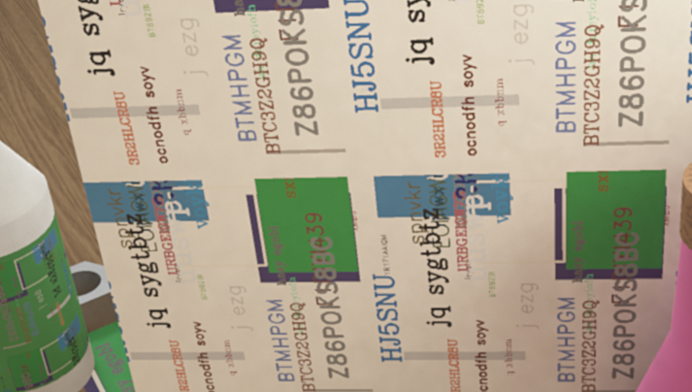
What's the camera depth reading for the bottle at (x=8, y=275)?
57.9 cm
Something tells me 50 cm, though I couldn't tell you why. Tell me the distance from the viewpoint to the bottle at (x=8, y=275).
57.9 cm
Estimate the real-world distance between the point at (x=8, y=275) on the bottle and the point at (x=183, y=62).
26.4 cm
